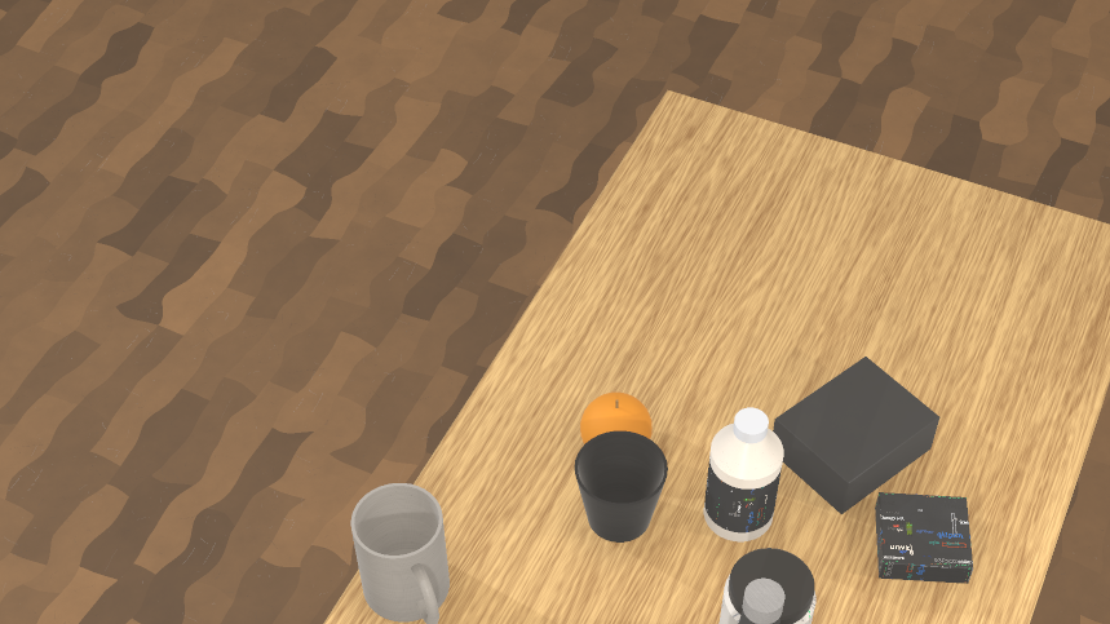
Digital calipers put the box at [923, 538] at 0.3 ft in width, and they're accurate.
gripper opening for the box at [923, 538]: 0.3 ft
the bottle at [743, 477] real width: 0.2 ft
